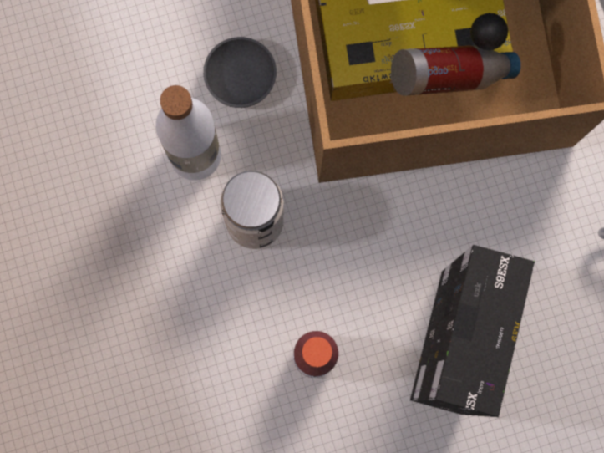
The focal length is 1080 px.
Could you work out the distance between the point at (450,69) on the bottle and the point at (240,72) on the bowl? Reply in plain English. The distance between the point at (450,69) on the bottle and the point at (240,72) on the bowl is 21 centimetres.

Measured in 3D, the distance from the point at (450,69) on the bottle to the point at (240,72) on the bowl is 21 centimetres.

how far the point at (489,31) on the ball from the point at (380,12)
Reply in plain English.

The 3D distance between the point at (489,31) on the ball and the point at (380,12) comes to 11.2 centimetres.

